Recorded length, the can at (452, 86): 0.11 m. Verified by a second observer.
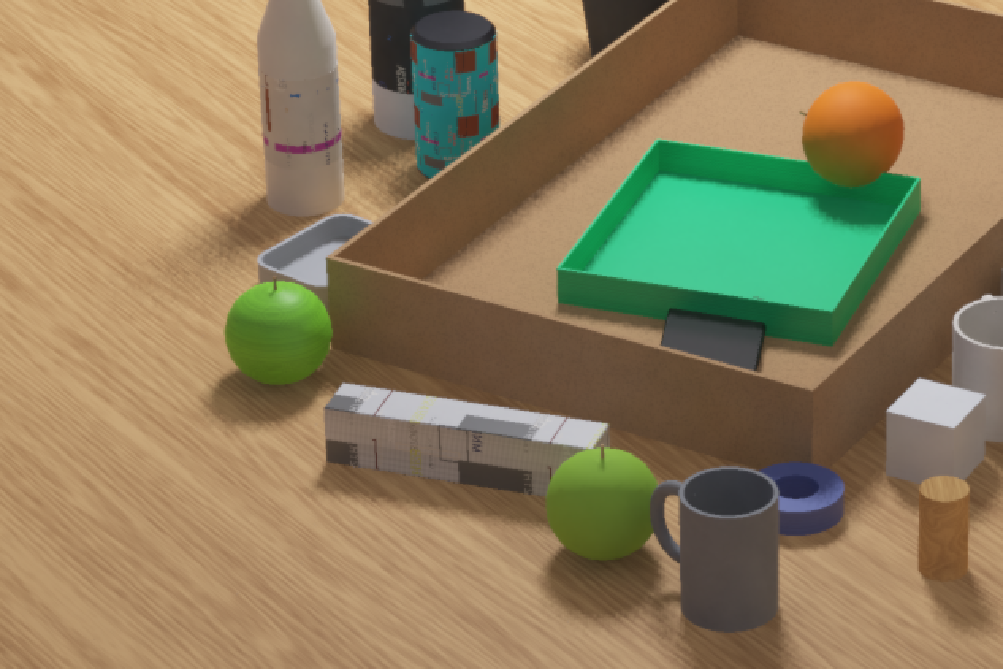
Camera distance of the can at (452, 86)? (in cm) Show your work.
True size ≈ 11.0 cm, as given
Endpoints: (452, 11), (459, 157)
Apparent size = √((459 - 452)² + (157 - 11)²) = 146 px
Focal length ≈ 4660 px
Depth = focal length · true size / apparent size = 4660 · 11.0 / 146 = 351.1 cm
